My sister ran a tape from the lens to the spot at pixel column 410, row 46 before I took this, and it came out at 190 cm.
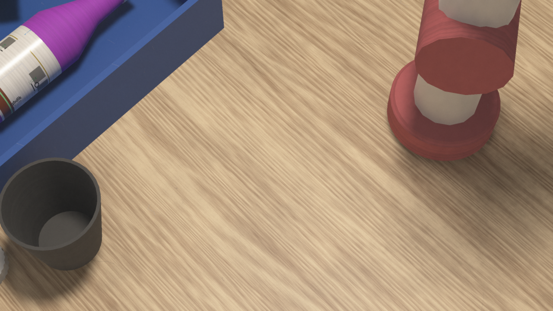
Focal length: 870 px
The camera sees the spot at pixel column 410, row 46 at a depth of 190 cm.
